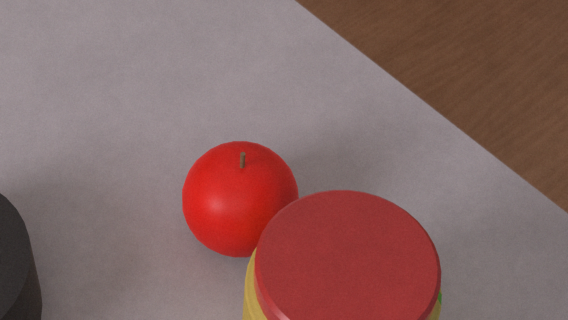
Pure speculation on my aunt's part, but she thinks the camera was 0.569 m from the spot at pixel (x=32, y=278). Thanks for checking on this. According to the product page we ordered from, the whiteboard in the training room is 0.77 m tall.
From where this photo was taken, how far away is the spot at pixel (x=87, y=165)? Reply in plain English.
The scene depth at the spot at pixel (x=87, y=165) is 0.595 m.
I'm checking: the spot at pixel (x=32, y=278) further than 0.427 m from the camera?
yes
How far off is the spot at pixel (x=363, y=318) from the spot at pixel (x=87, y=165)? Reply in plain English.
The vector from the spot at pixel (x=87, y=165) to the spot at pixel (x=363, y=318) has a length of 0.221 m.
